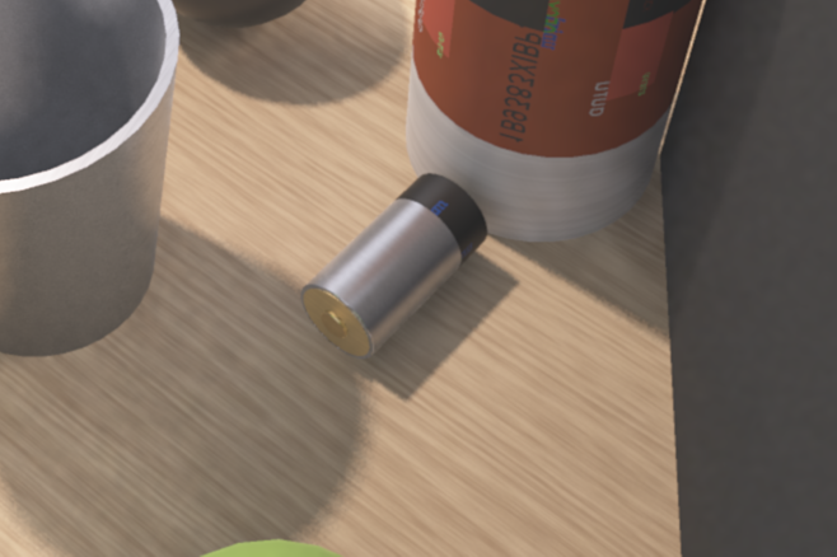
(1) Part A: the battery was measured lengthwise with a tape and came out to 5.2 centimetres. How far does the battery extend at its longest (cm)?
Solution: 5.2 centimetres
